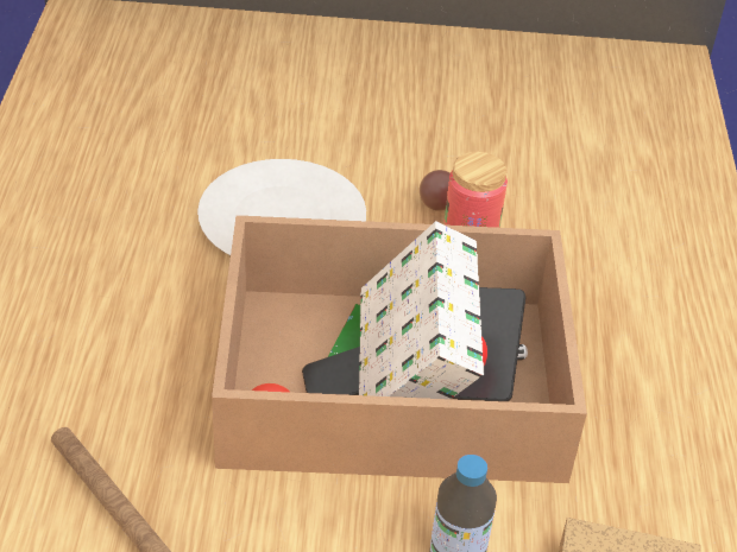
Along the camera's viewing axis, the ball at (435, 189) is 1.76 m out.
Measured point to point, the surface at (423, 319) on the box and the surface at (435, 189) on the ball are 0.38 m apart.
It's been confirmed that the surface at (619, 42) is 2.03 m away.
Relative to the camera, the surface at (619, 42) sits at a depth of 2.03 m.
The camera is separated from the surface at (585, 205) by 1.73 m.
